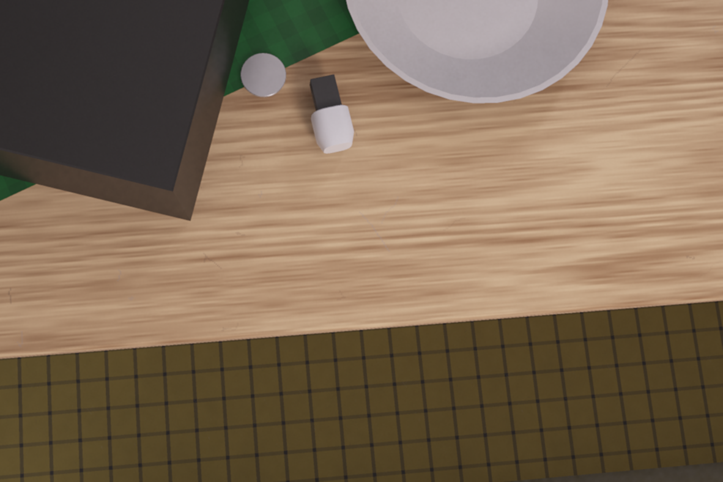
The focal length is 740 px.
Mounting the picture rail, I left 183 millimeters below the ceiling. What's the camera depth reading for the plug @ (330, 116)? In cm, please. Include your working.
Real size ≈ 2.0 cm
Opposite edges: (310, 118), (348, 109)
Apparent size = √((348 − 310)² + (118 − 109)²) = 39 px
Distance from the camera = focal length × real size ÷ apparent size = 740 × 2.0 ÷ 39 = 37.9 cm
